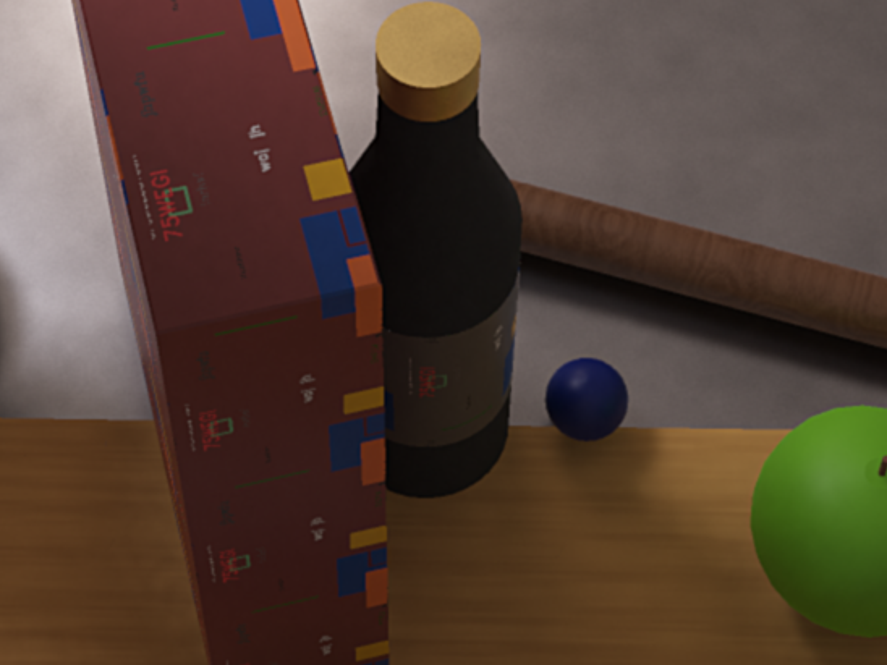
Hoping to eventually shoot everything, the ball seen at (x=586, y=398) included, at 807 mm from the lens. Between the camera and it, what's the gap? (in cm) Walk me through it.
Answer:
Actual span ≈ 2.8 cm
Edges: (546, 399), (627, 399)
Span in pixels = 627 − 546 = 81 px
Focal length ≈ 2550 px
Distance from the camera = focal length × actual span / span in pixels = 2550 × 2.8 / 81 = 88.1 cm
